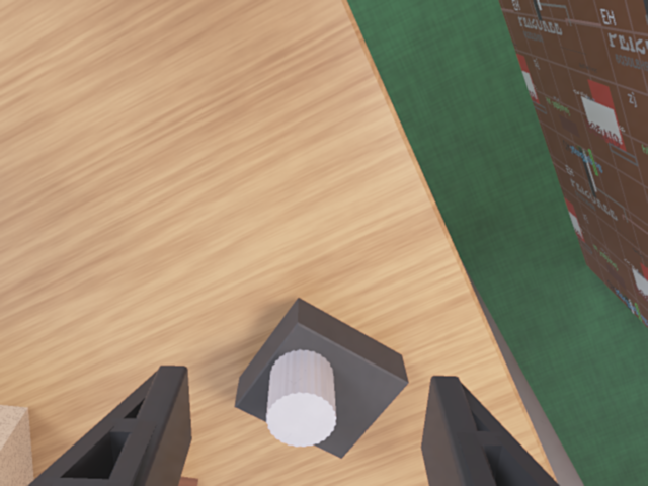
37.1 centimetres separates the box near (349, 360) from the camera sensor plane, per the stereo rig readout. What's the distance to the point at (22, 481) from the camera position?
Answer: That's 42.8 centimetres.
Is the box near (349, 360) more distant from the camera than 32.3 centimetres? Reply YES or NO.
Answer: YES
